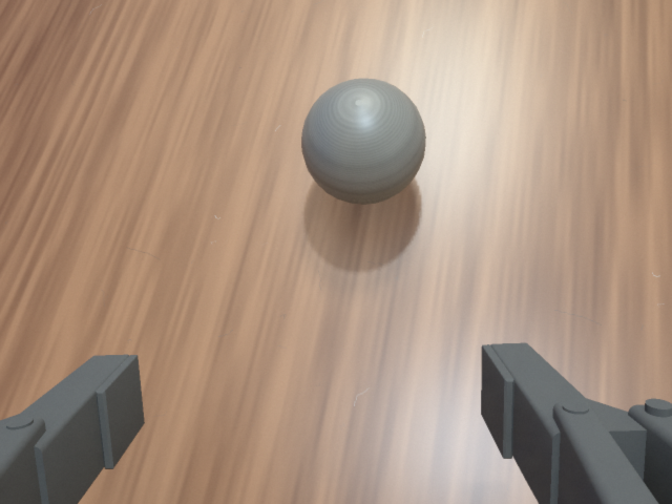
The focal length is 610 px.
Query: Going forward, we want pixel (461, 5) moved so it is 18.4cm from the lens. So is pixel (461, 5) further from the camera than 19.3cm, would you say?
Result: yes
